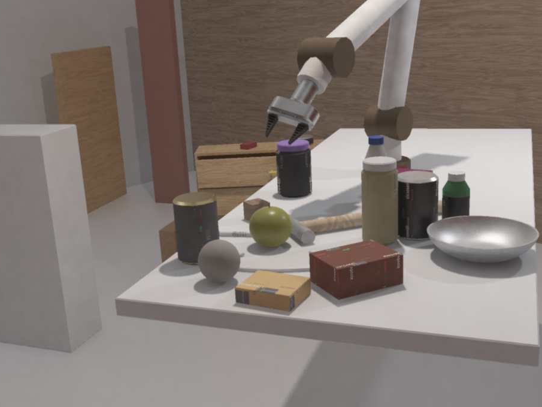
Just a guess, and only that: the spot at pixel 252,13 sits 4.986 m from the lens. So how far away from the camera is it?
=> 4.606 m.
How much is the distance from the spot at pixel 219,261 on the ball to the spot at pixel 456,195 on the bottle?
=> 0.473 m.
